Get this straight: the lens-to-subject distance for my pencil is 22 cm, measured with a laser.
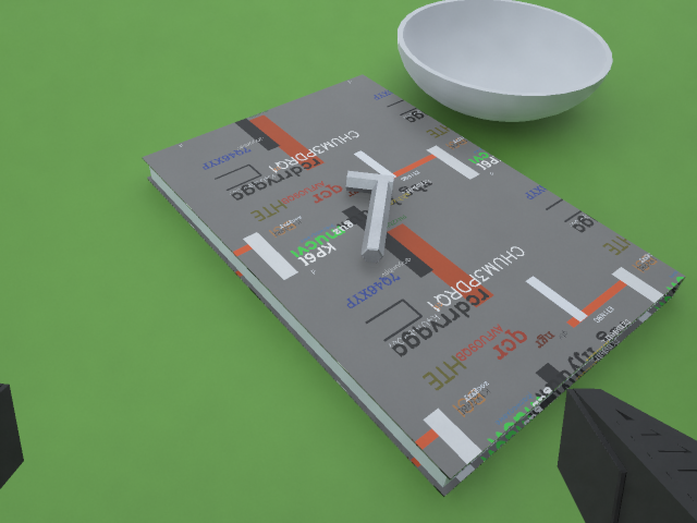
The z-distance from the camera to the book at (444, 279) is 23 cm.
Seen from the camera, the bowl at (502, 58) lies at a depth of 37 cm.
